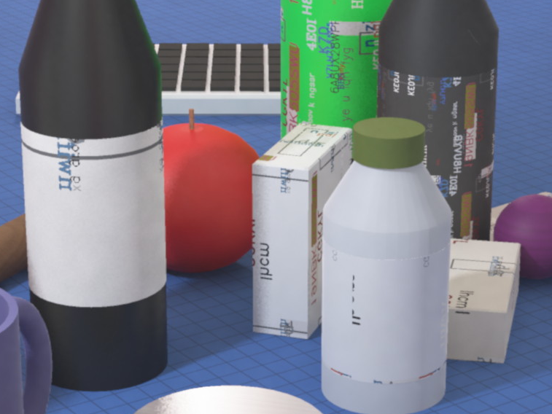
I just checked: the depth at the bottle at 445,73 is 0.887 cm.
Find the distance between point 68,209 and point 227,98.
Around 0.417 m, point to point.
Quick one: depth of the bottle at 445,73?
I think there's been a mix-up: it looks like 0.887 m, not 0.887 cm.
